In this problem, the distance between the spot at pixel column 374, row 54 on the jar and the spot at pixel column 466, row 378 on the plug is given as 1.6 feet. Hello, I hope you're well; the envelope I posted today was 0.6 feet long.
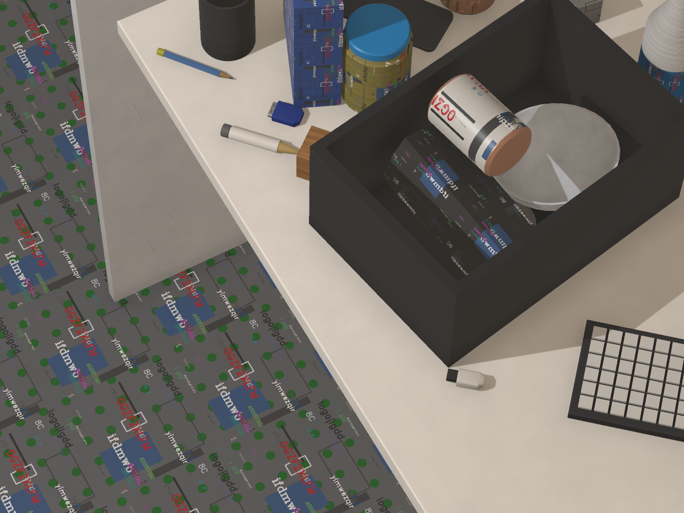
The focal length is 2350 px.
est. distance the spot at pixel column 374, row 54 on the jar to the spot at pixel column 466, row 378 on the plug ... 1.6 feet
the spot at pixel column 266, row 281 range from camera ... 14.9 feet
